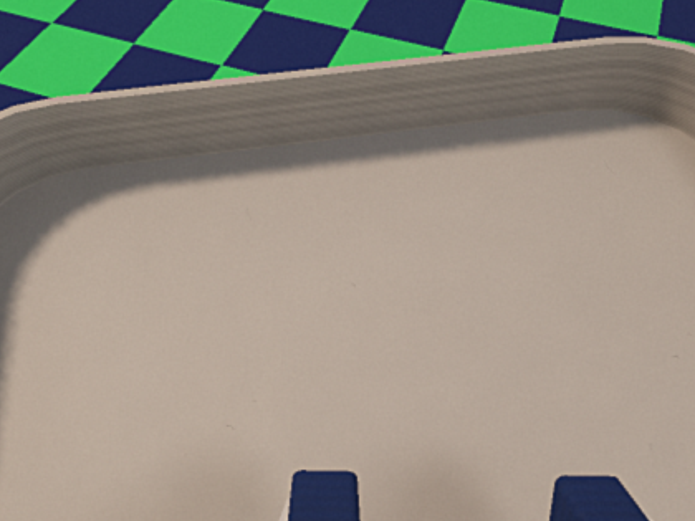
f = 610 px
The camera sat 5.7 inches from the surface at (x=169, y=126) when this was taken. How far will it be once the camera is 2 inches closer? 3.7 inches
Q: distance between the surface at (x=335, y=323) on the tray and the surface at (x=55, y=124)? 3.1 inches
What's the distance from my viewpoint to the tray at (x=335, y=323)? 5 inches
